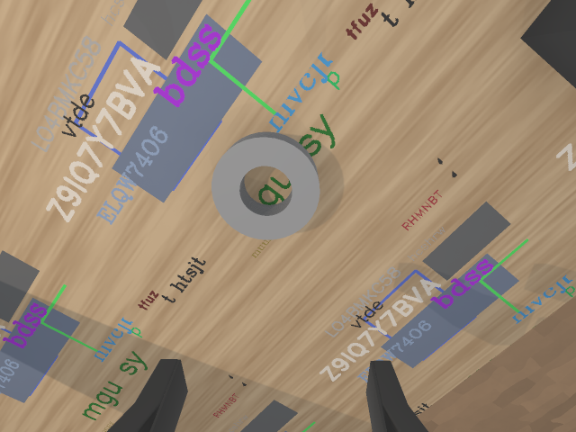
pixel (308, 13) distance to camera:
0.19 metres
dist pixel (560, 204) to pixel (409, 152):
0.114 metres
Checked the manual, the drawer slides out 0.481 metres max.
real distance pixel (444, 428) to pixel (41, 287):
1.667 metres
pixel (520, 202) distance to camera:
0.227 metres
